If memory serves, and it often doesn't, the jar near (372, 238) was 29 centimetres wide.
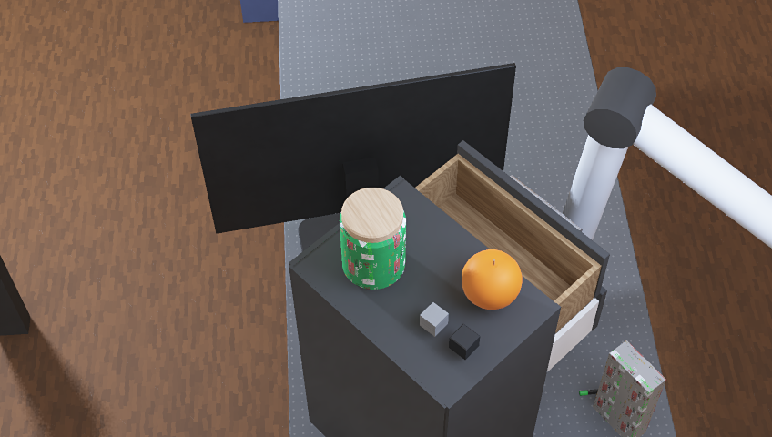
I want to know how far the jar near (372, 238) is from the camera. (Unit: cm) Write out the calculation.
Physical span ≈ 8.3 cm
Edges: (340, 238), (405, 238)
Span in the image = 405 - 340 = 65 px
Focal length ≈ 1210 px
Distance from the camera = focal length · physical span / span in the image = 1210 · 8.3 / 65 = 154.5 cm
